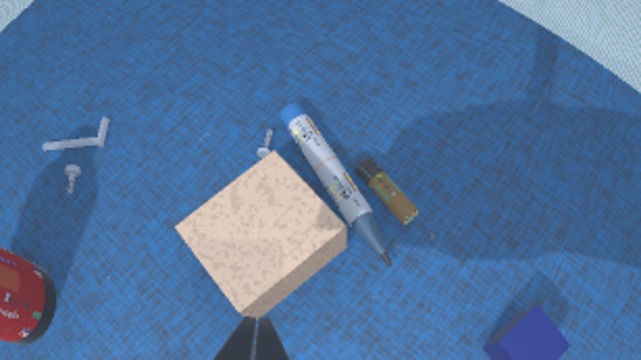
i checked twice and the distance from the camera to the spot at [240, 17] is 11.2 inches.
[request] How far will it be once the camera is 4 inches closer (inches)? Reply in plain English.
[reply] That would be 7.2 inches.
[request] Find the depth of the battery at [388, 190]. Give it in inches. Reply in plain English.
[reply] The range from the camera to the battery at [388, 190] is 8.4 inches.
